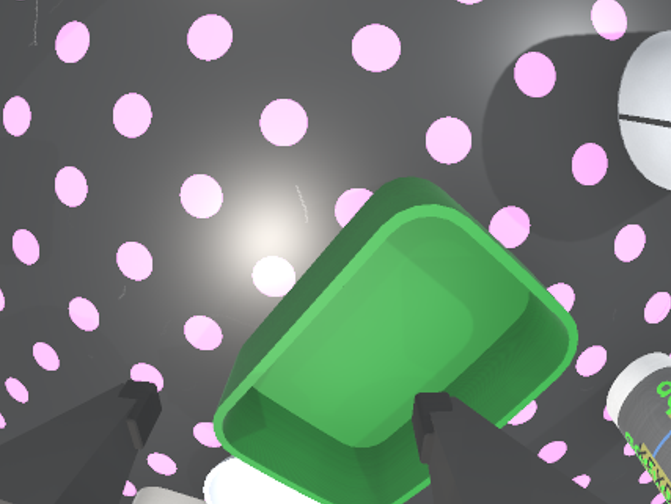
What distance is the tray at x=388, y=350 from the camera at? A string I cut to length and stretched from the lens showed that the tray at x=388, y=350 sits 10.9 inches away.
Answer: 10.9 inches
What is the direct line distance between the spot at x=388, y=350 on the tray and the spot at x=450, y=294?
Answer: 2.1 inches
